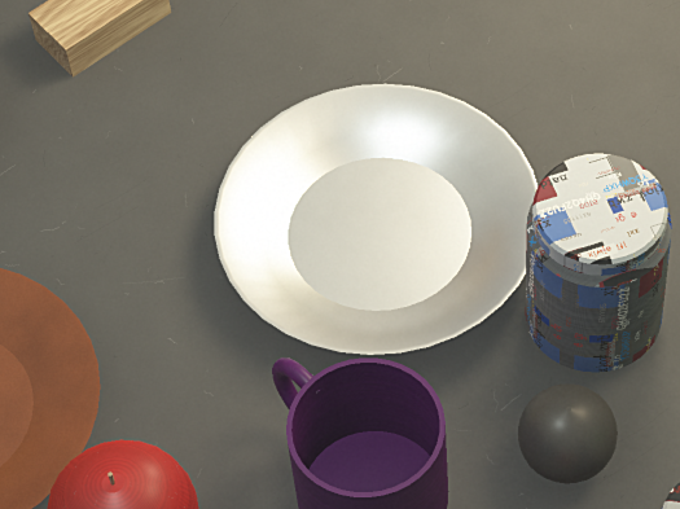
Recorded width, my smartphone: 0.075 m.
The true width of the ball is 0.06 m.
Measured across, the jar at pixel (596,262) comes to 0.08 m.
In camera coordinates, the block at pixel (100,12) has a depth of 1.46 m.
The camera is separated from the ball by 1.26 m.
